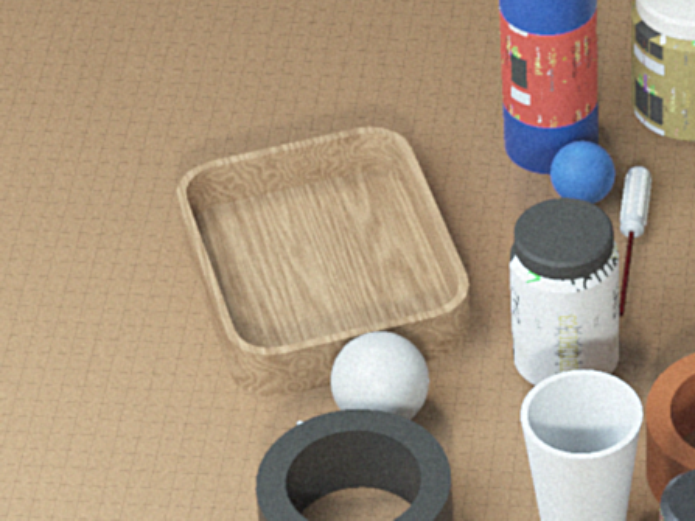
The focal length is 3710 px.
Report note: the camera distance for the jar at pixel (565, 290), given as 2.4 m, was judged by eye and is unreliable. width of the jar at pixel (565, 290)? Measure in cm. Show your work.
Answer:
Distance from the camera ~ 214.6 cm
Edges: (512, 291), (618, 291)
Size in the image = 618 - 512 = 106 px
Actual size = distance from the camera * size in the image / focal length = 214.6 * 106 / 3710 = 6.1 cm
